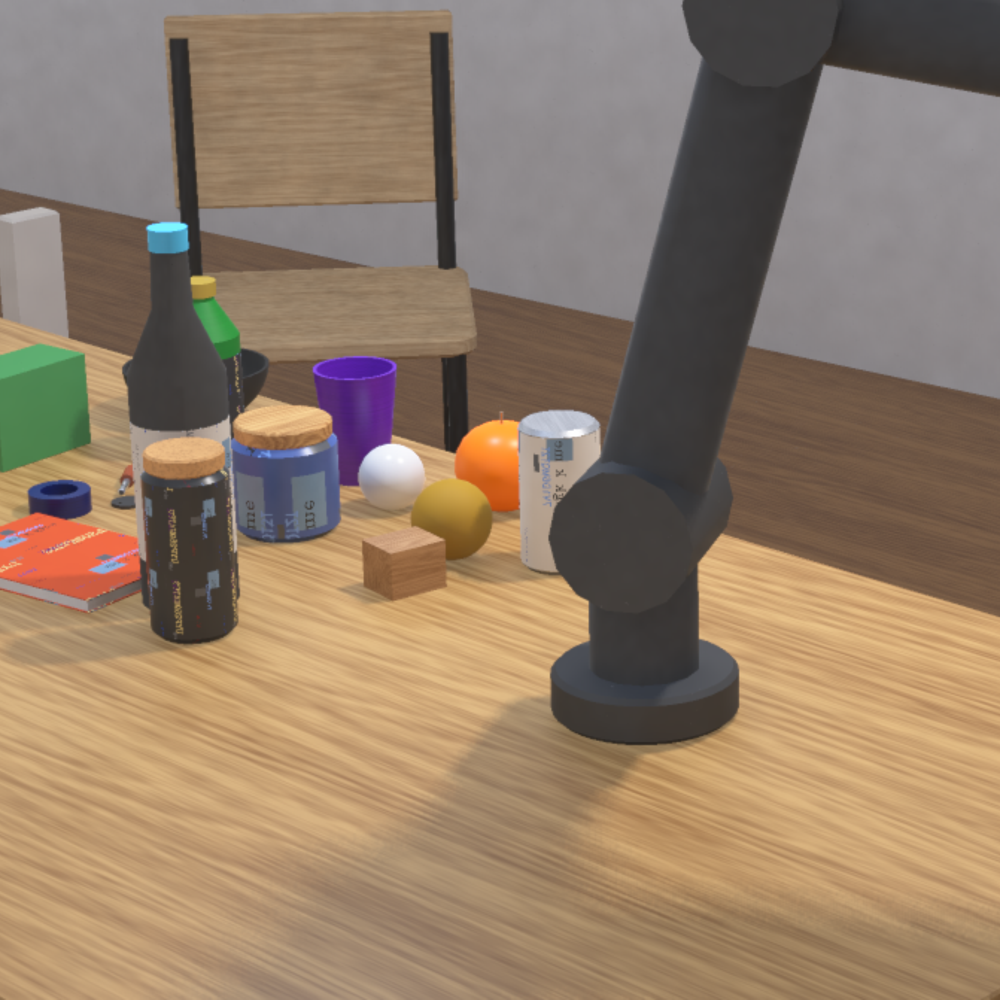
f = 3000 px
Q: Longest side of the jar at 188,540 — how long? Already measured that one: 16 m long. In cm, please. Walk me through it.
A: 16 m can't be right, so I'll go by the picture.
Distance from the camera ~ 226.0 cm
Edge pixels: (182, 439), (196, 642)
Span in the image = sqrt((196 - 182)**2 + (642 - 439)**2) = 203 px
True span = distance from the camera * span in the image / focal length = 226.0 * 203 / 3000 = 15.3 cm
